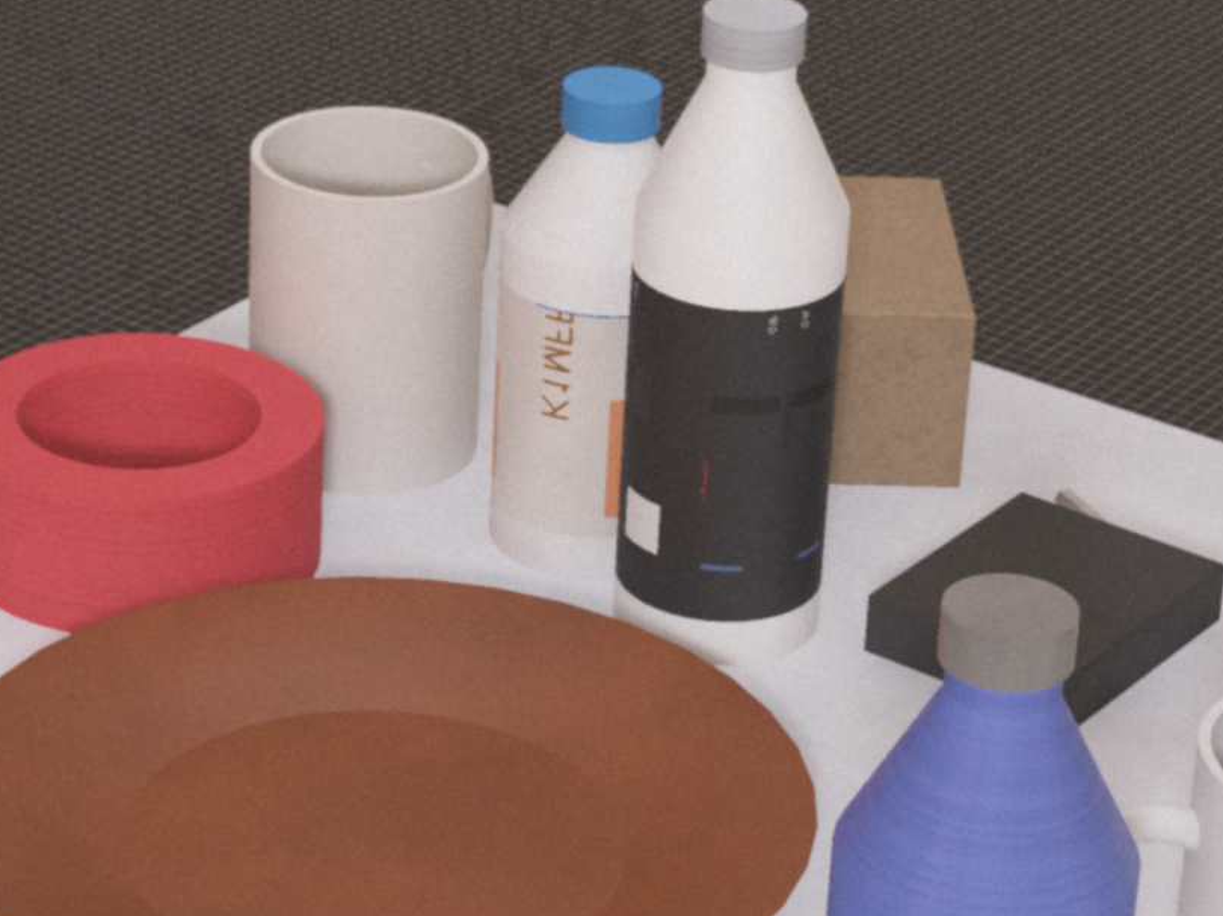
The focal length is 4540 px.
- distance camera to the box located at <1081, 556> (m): 1.4
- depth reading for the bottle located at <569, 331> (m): 1.4
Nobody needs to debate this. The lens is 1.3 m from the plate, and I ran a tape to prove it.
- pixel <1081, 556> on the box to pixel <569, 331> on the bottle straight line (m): 0.2
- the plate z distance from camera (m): 1.3
